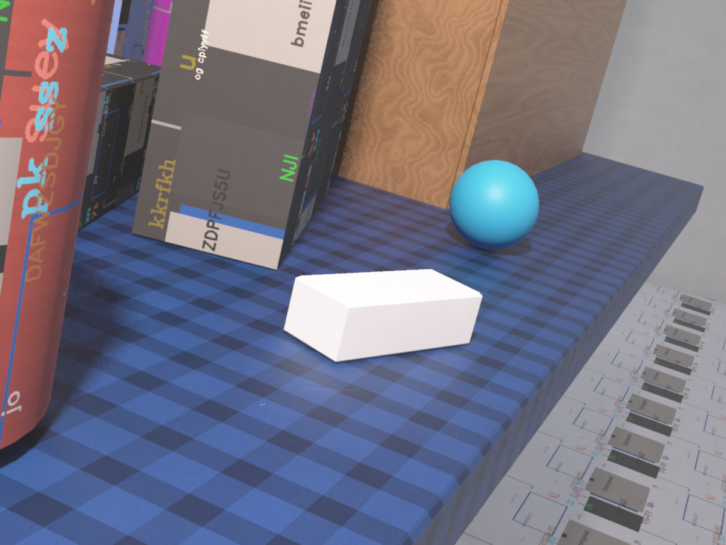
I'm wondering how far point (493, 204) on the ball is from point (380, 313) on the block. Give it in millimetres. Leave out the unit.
187
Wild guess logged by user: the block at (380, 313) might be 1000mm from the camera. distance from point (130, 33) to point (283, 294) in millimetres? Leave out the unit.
279
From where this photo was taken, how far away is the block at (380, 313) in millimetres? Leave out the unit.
317
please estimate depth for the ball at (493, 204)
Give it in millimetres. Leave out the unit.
489
